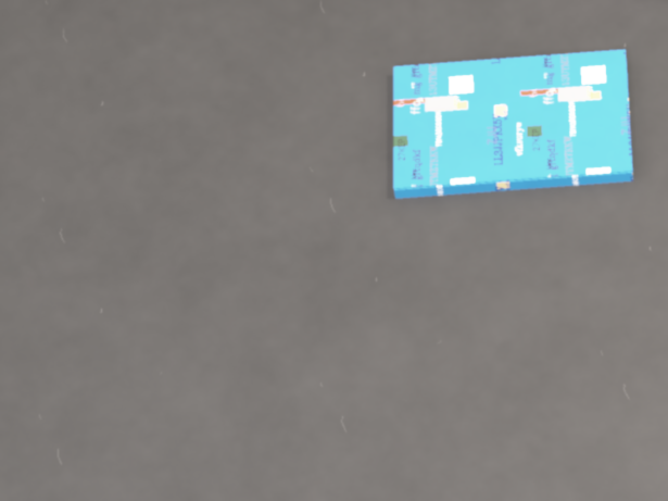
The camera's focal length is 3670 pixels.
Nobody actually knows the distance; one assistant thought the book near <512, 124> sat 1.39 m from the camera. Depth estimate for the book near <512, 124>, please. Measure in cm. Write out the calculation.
Physical span ≈ 19.2 cm
Edges: (394, 132), (629, 115)
Span in the image = √((629 − 394)² + (132 − 115)²) = 236 px
Distance = focal length × physical span ÷ span in the image = 3670 × 19.2 ÷ 236 = 298.6 cm
